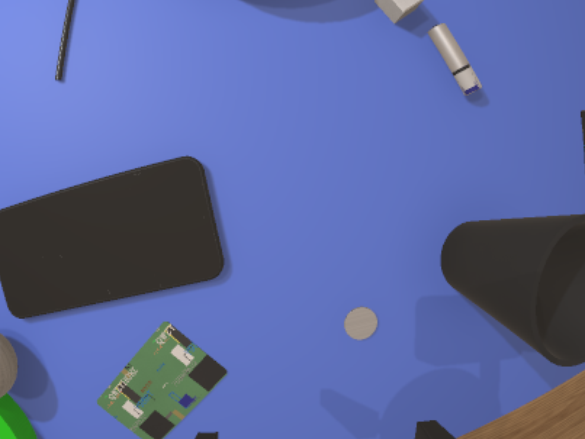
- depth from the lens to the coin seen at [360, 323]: 25.4 cm
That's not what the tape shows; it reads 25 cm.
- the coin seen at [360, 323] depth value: 25 cm
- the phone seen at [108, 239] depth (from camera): 22.6 cm
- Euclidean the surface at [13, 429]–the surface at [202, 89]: 26.9 cm
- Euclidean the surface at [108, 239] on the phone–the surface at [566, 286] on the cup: 26.9 cm
